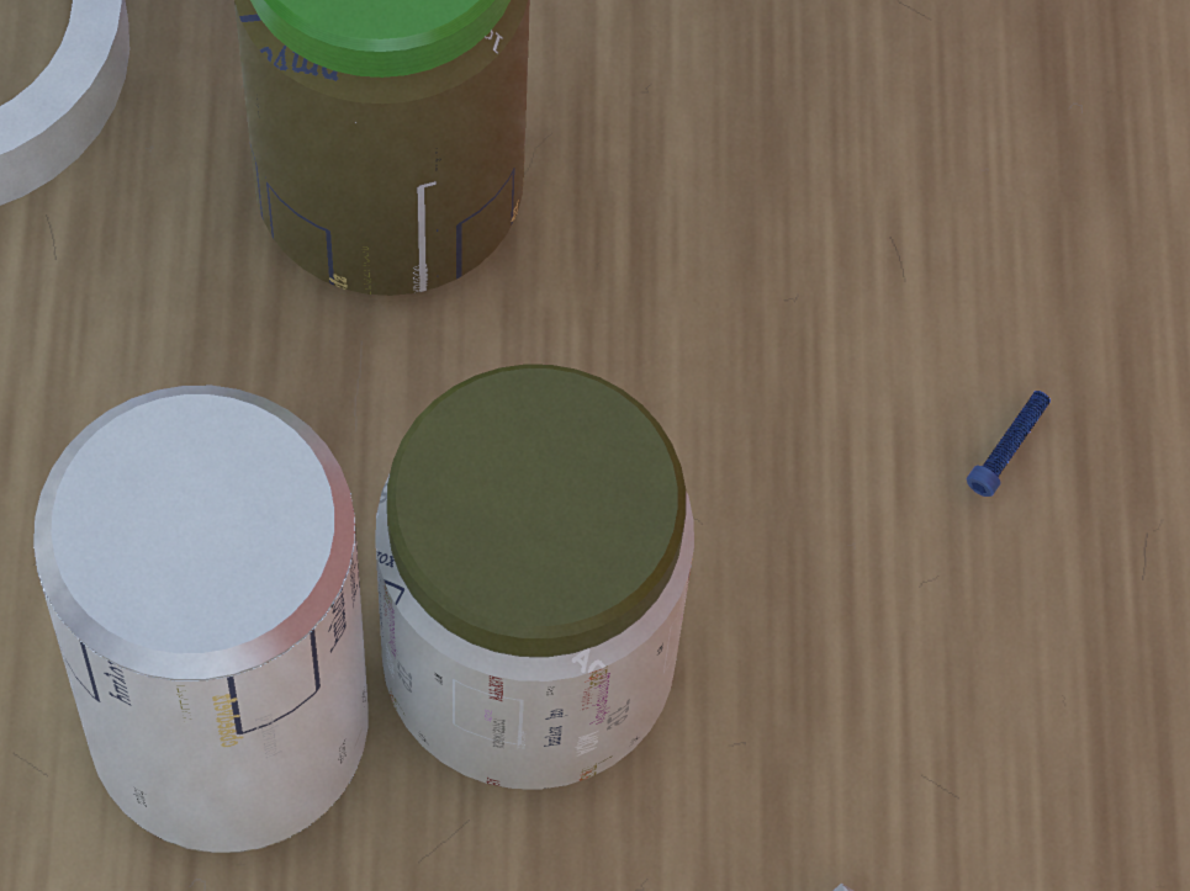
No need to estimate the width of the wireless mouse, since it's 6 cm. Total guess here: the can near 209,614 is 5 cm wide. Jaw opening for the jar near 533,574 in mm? approx. 68mm
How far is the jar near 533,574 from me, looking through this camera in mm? approx. 726mm
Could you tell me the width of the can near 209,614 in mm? approx. 62mm
